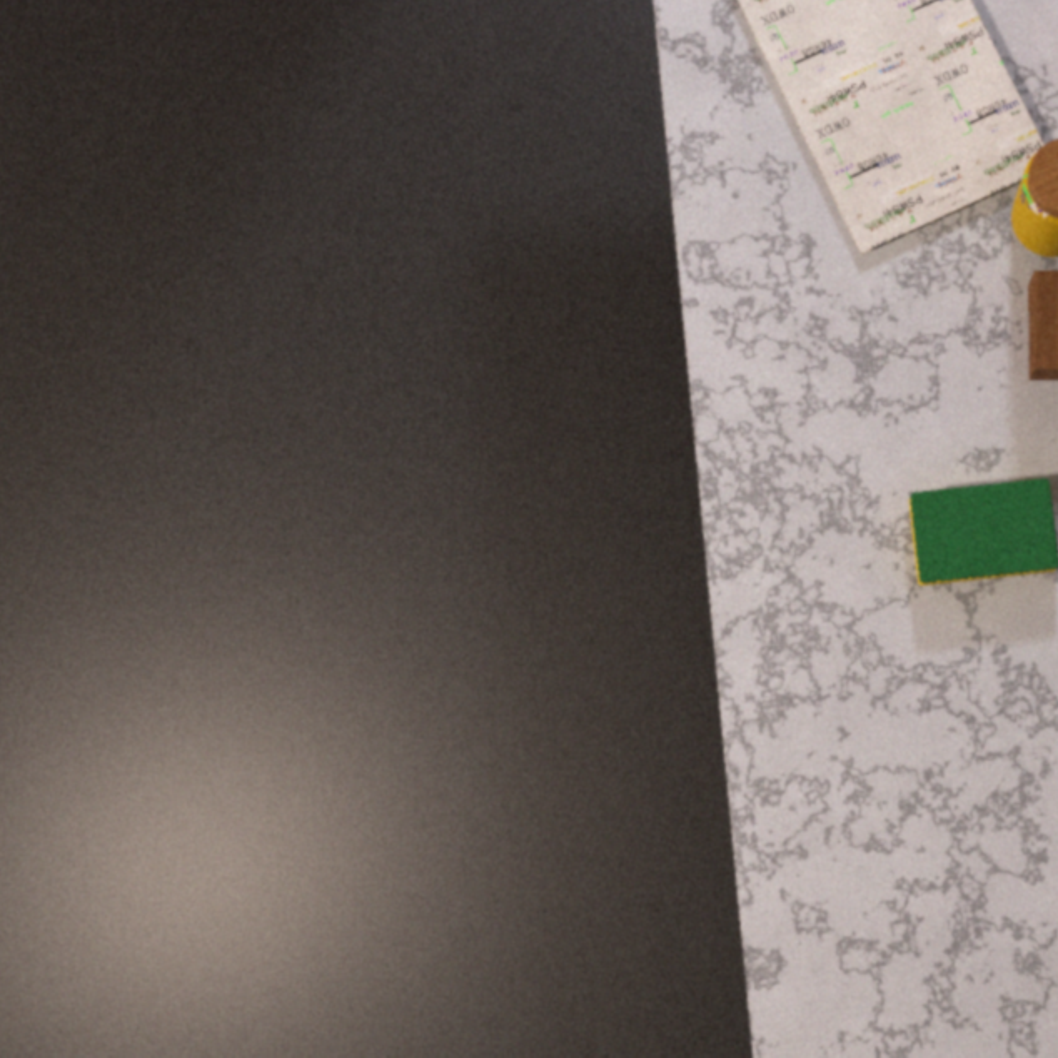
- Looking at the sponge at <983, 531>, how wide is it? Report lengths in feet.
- About 0.2 feet.
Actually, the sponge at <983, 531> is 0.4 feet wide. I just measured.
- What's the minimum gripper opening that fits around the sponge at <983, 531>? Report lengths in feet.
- 0.4 feet
